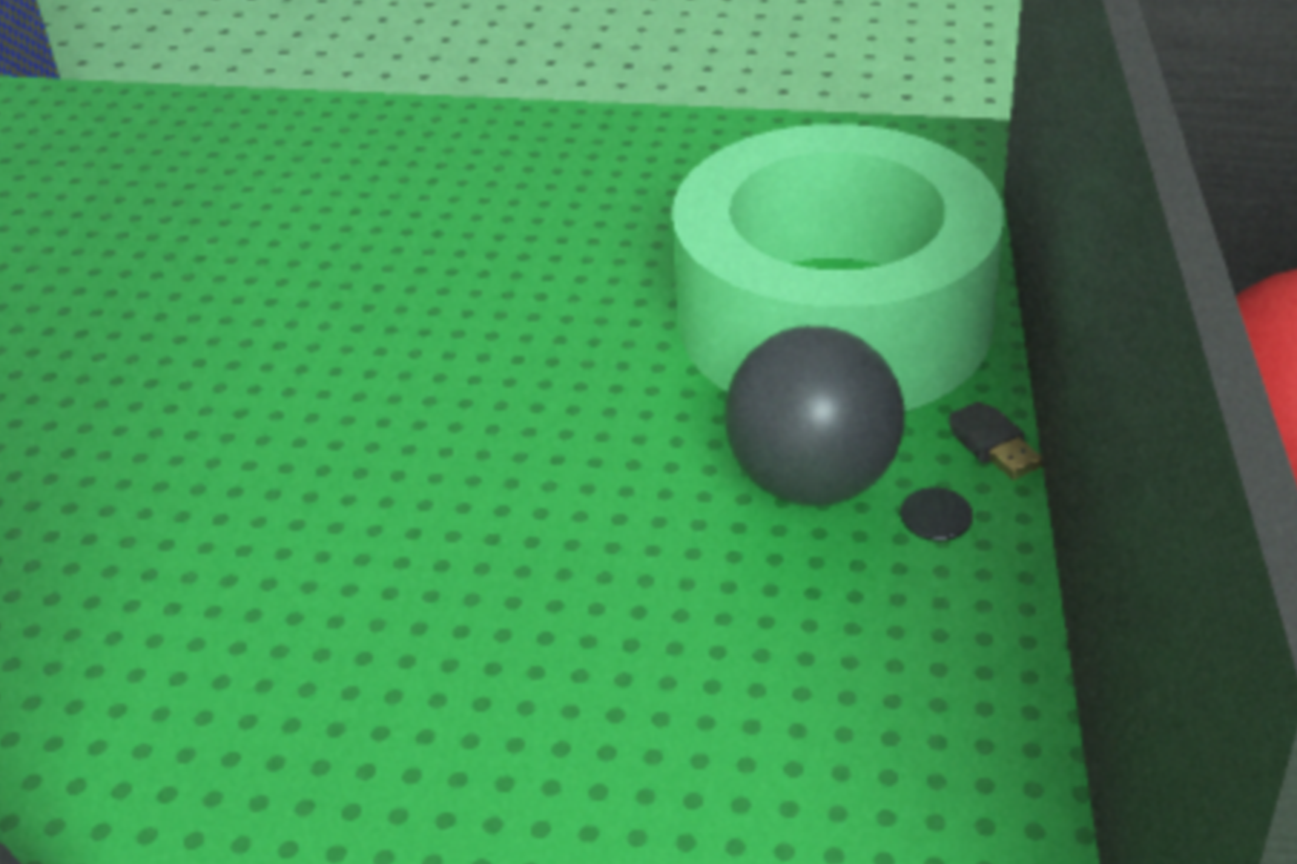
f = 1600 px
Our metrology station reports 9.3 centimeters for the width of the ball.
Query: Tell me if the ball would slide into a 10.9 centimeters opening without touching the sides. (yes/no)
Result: yes
